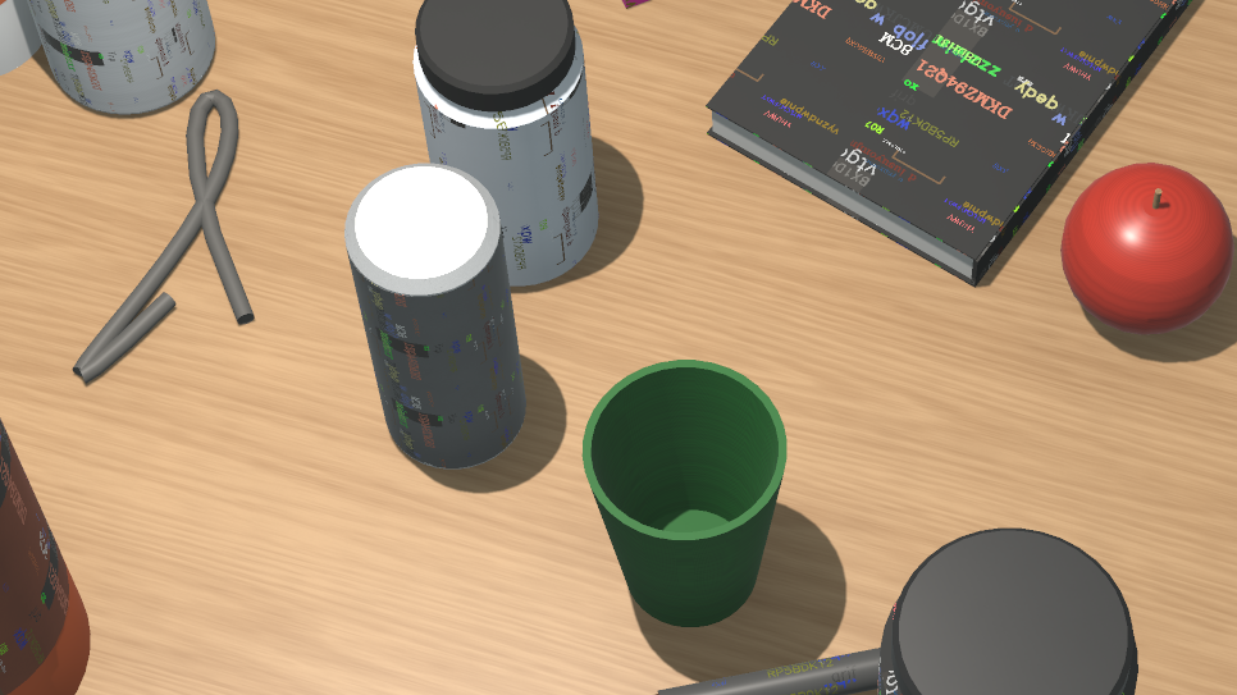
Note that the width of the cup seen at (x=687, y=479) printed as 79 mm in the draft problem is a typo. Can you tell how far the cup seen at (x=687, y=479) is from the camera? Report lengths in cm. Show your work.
Real size ≈ 6.7 cm
Endpoints: (605, 523), (786, 455)
Size in the image = √((786 - 605)² + (523 - 455)²) = 193 px
Focal length ≈ 3200 px
Distance = focal length · real size / size in the image = 3200 · 6.7 / 193 = 111.1 cm
